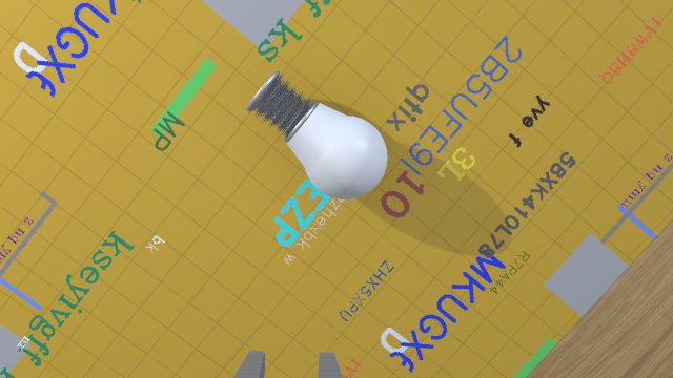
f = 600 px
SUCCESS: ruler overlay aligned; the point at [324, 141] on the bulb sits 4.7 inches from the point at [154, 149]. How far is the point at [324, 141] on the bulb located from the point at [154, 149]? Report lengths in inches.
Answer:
4.7 inches
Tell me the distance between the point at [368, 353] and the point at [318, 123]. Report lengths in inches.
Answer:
~6.8 inches
